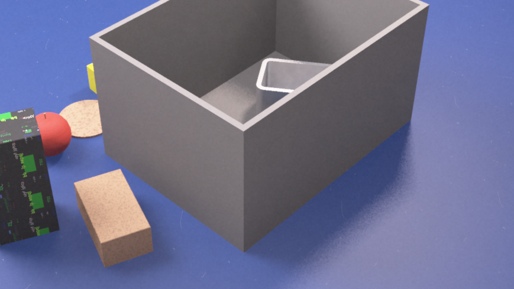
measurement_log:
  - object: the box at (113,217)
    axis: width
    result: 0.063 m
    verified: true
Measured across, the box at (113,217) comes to 0.063 m.
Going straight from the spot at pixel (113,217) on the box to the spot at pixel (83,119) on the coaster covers 0.229 m.
